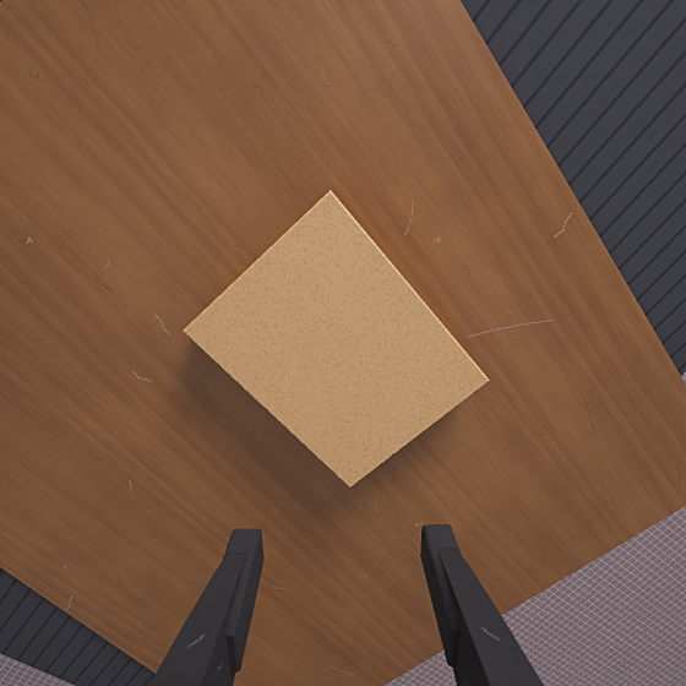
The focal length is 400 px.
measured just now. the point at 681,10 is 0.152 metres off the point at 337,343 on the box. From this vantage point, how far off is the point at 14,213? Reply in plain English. The depth is 0.136 metres.
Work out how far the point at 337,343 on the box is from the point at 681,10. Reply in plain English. 0.152 metres
